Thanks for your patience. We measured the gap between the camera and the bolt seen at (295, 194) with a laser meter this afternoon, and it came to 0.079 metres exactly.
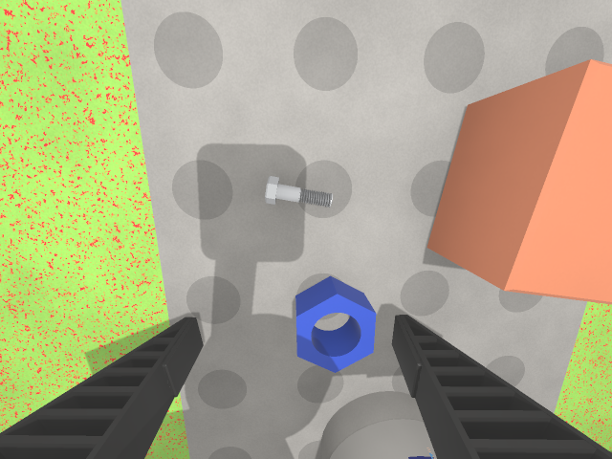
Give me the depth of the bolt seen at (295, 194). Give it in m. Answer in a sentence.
You said it's 0.079 metres.
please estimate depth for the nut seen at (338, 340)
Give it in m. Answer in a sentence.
That's 0.093 metres.
